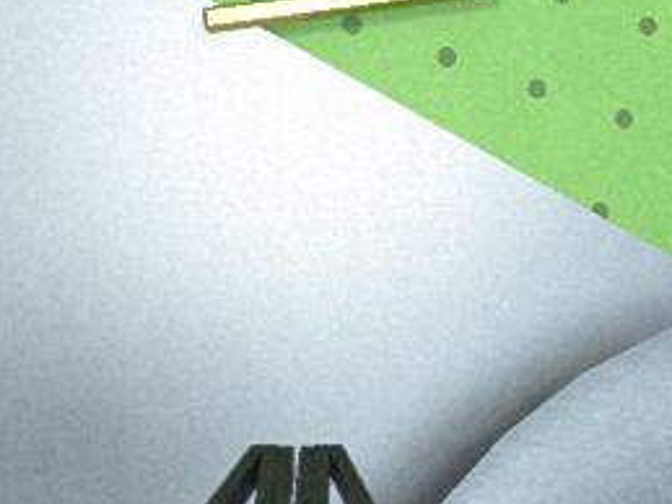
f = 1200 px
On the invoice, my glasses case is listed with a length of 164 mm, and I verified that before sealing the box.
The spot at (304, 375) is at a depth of 233 mm.
